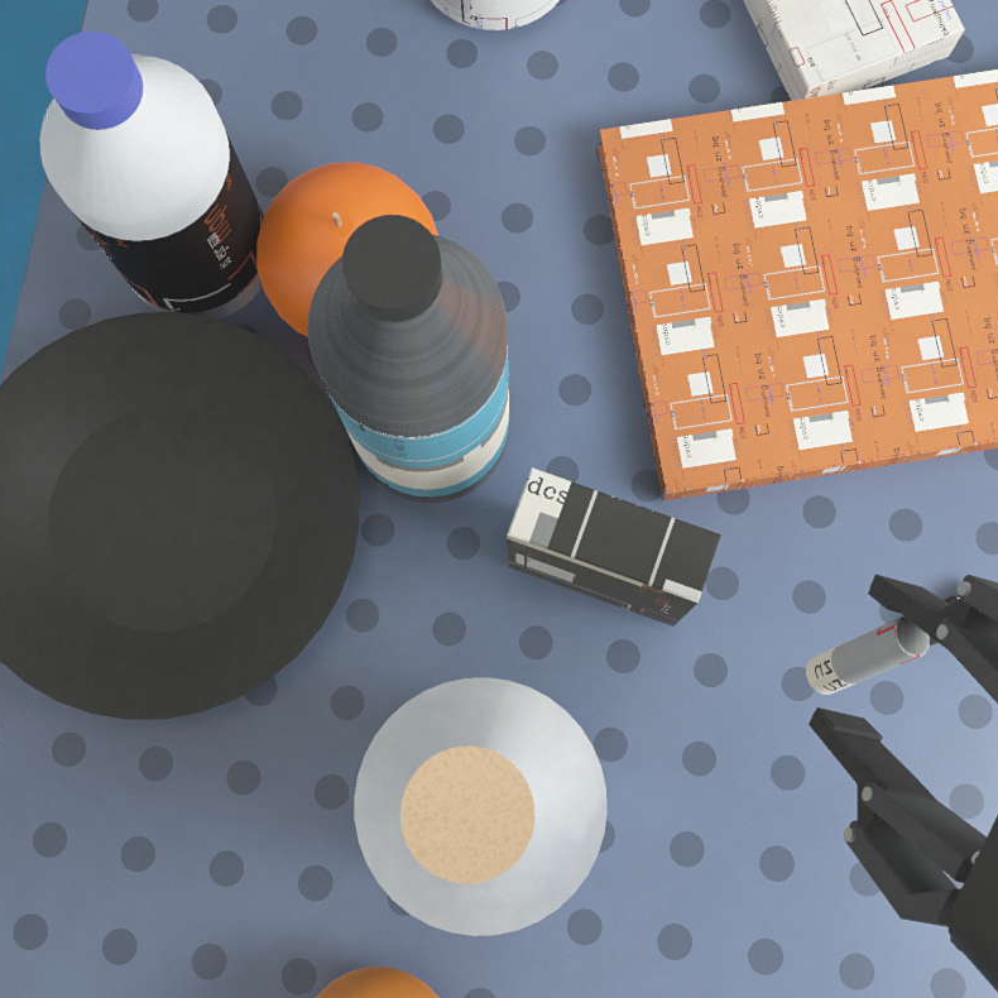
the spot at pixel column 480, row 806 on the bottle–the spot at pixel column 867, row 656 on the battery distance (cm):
21
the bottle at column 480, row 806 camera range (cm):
32
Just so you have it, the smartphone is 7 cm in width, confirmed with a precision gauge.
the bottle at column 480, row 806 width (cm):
7
